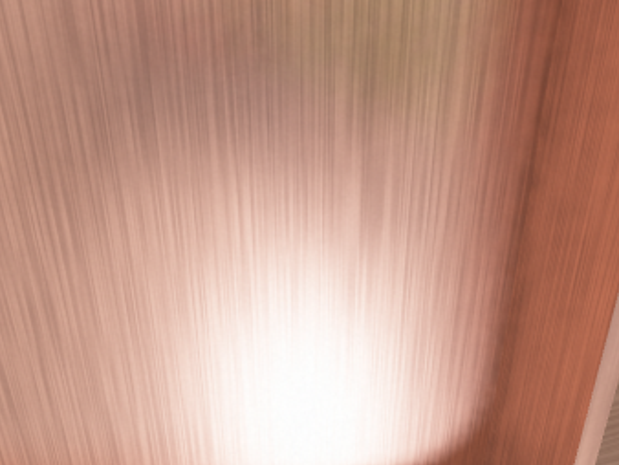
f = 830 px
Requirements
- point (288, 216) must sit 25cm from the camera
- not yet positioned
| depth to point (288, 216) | 16.1cm. |
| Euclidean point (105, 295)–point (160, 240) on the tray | 1.8cm. |
